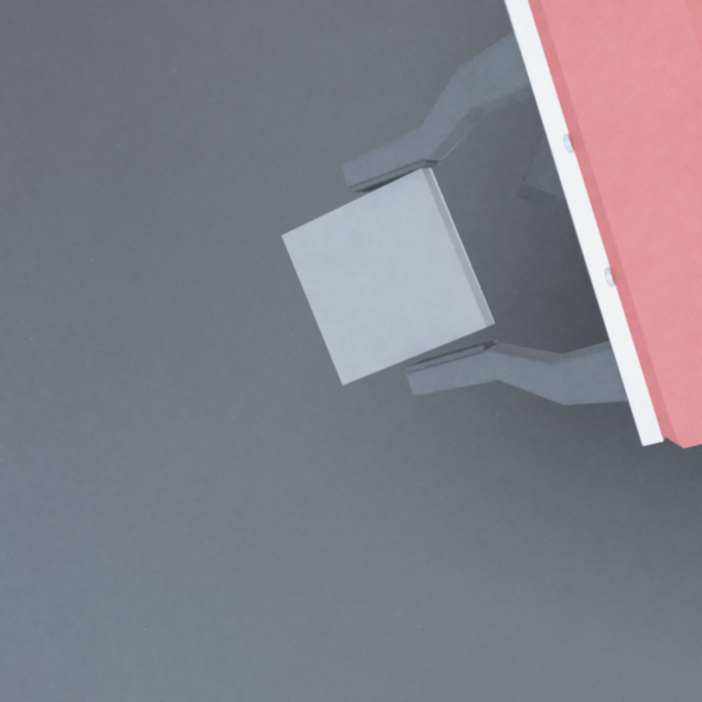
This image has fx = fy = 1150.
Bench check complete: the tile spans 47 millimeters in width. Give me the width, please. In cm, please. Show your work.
Physical size = 4.7 cm (from the question)
Answer: 4.7 cm
